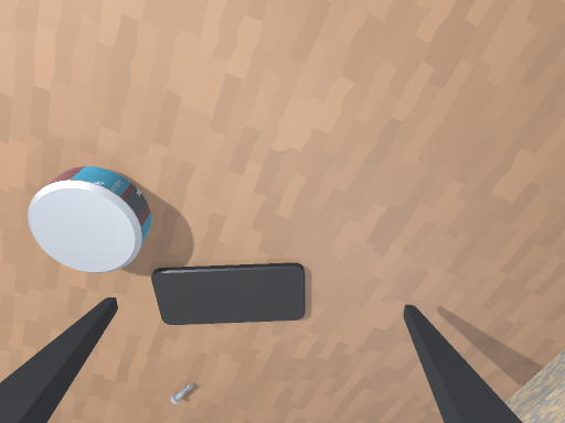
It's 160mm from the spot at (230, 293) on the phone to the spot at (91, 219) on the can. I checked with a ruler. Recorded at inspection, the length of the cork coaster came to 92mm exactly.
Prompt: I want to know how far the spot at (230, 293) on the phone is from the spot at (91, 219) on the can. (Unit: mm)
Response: 160mm

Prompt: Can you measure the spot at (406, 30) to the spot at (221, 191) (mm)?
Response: 208mm

